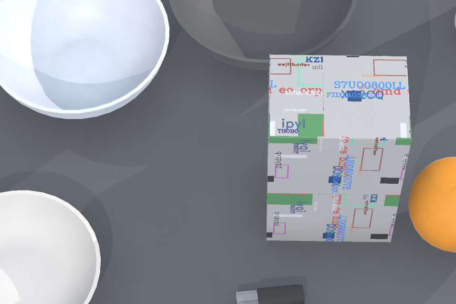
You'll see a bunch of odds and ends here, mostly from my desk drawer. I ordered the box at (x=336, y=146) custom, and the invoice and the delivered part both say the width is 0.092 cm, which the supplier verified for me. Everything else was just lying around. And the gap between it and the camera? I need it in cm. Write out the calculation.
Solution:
0.092 cm can't be right, so I'll go by the picture.
Real size: about 9.2 cm
Edges: (268, 147), (409, 149)
Apparent size = sqrt((409 - 268)^2 + (149 - 147)^2) = 141 px
Focal length: about 1270 px
Depth = focal length * real size / apparent size = 1270 * 9.2 / 141 = 82.9 cm
